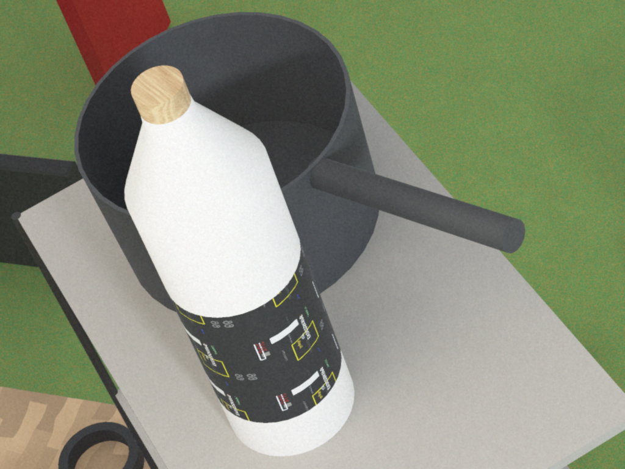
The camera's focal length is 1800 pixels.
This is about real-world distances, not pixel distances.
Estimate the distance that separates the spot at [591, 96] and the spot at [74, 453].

62.5in

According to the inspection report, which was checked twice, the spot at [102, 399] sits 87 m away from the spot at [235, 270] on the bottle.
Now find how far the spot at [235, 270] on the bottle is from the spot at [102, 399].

It looks closer to 87.3in, so I'd double-check that 87 m.

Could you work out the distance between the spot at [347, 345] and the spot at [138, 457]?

36.6in

